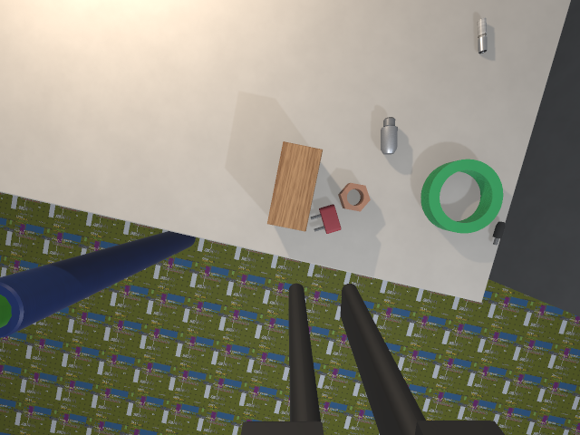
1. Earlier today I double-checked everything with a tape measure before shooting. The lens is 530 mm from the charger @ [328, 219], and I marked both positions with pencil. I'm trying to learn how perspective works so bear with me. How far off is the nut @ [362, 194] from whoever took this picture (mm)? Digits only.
528
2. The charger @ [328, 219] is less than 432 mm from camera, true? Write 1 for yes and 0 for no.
0
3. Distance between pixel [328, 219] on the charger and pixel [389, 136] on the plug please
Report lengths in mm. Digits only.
198
